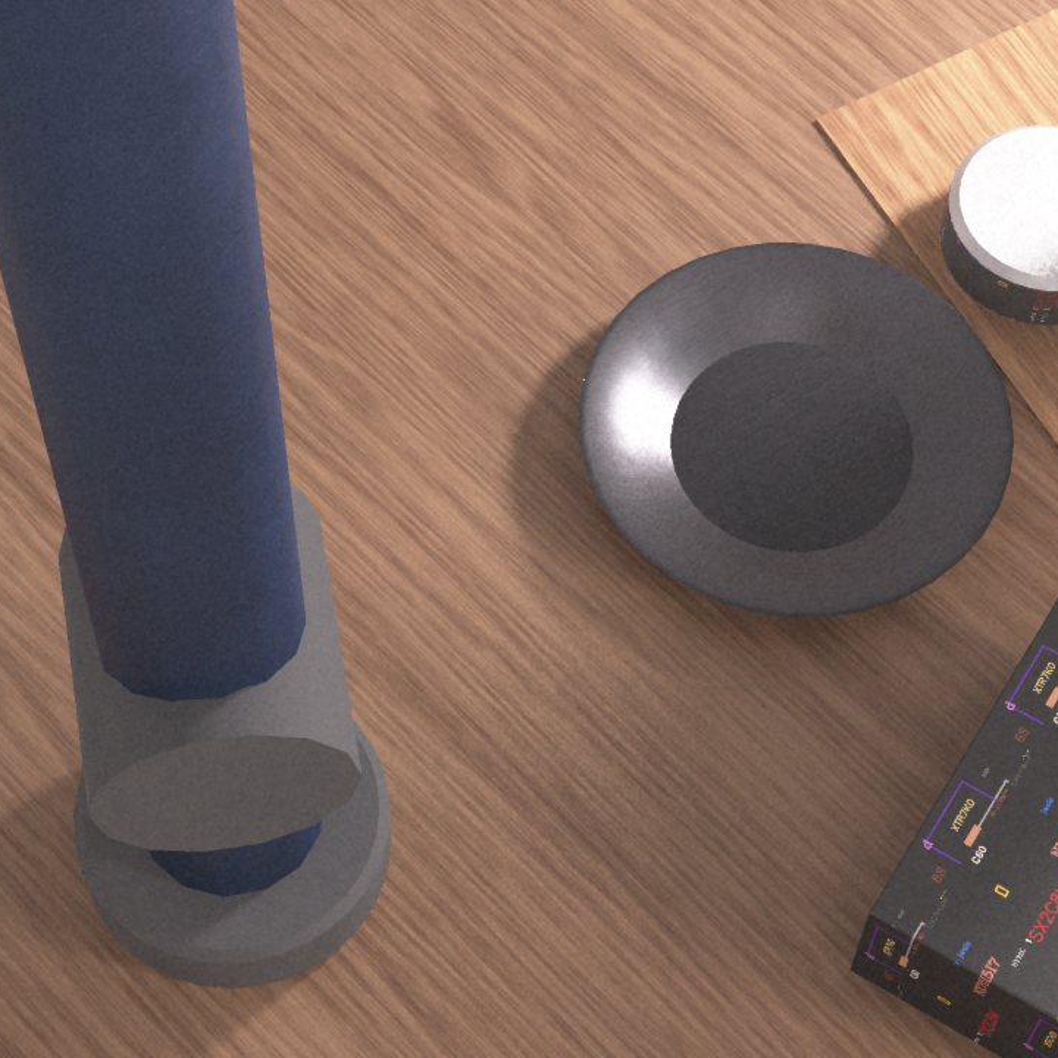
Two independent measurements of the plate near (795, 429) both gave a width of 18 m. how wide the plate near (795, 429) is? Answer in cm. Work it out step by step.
18 m can't be right, so I'll go by the picture.
Distance from the camera ≈ 122.9 cm
Edges: (579, 429), (1011, 429)
Size in pixels = 1011 − 579 = 432 px
Focal length ≈ 2990 px
Physical size = distance from the camera × size in pixels ÷ focal length = 122.9 × 432 ÷ 2990 = 17.8 cm
